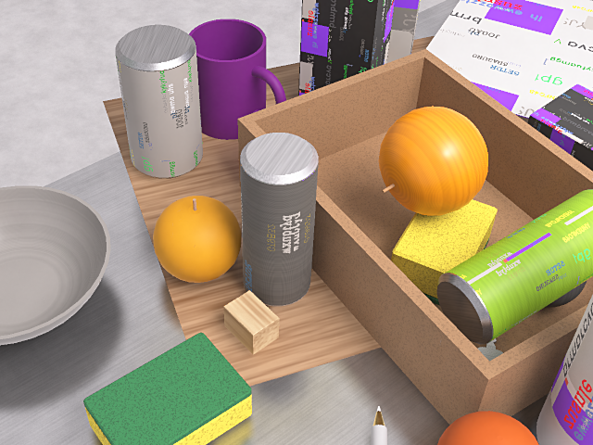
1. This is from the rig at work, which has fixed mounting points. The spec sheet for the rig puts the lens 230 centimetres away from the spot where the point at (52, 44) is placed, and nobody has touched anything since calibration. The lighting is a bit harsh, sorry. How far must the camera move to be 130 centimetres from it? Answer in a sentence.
It works out to 100 centimetres.
